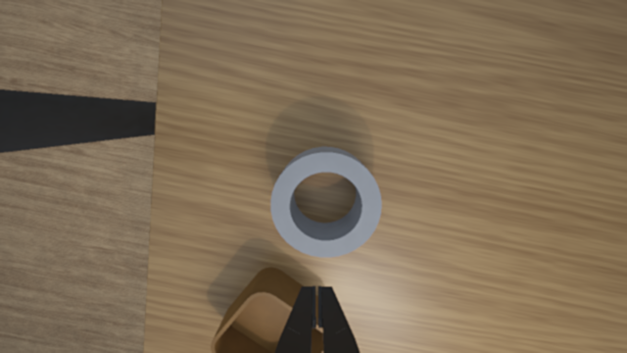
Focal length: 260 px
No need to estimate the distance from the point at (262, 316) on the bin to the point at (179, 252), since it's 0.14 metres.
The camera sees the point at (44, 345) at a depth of 1.553 metres.
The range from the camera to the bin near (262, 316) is 0.356 metres.
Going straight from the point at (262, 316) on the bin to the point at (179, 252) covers 0.14 metres.
